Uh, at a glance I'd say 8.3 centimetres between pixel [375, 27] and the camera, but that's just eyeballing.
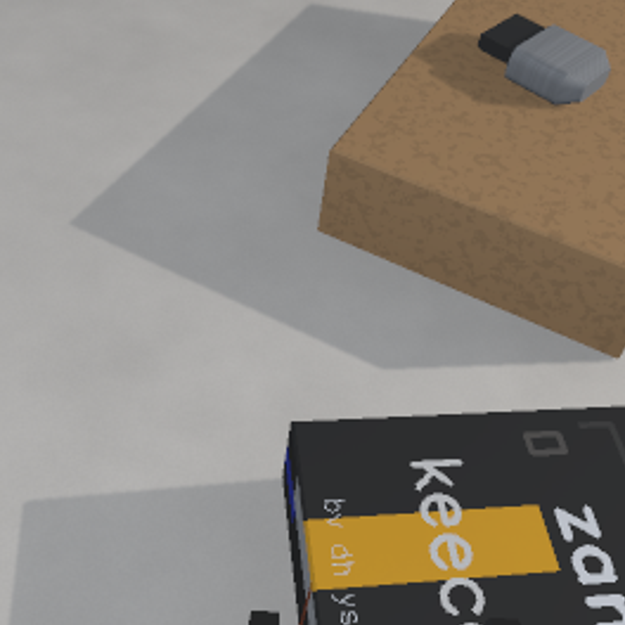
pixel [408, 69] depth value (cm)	27.2
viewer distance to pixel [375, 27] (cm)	35.6
